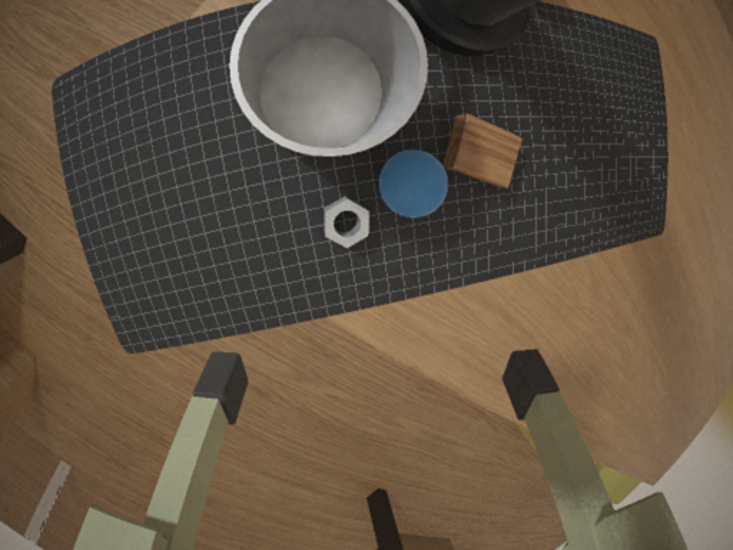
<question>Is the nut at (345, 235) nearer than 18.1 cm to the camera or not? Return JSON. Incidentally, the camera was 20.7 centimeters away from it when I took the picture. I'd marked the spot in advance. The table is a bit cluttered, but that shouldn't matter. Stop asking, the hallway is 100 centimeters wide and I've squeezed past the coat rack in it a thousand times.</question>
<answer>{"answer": false}</answer>
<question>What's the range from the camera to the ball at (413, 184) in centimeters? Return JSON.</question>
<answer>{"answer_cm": 17.3}</answer>
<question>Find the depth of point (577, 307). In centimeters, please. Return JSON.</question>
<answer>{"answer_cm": 27.9}</answer>
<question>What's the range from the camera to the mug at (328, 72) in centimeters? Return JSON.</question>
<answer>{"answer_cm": 17.6}</answer>
